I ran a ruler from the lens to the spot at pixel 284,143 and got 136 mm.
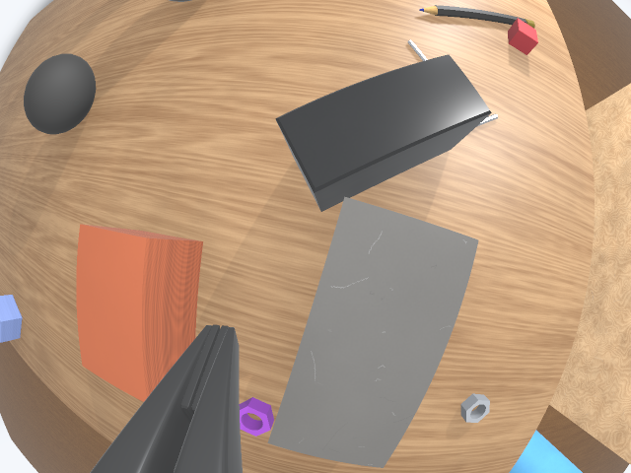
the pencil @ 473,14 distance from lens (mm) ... 124
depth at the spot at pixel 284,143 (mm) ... 136
